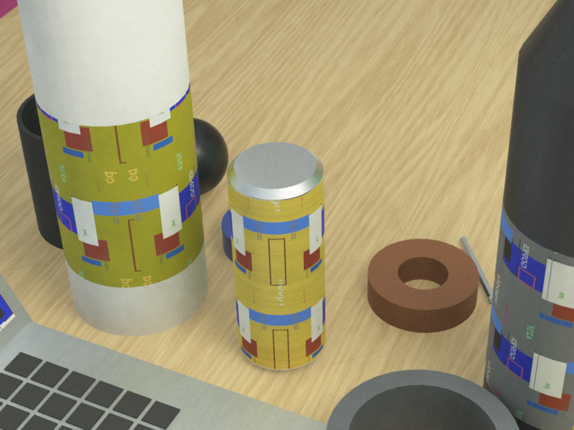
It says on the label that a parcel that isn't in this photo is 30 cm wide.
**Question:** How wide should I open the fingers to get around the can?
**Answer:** 5 cm

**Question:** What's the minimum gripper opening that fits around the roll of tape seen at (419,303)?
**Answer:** 7 cm

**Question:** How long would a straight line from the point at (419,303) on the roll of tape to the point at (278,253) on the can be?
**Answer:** 12 cm

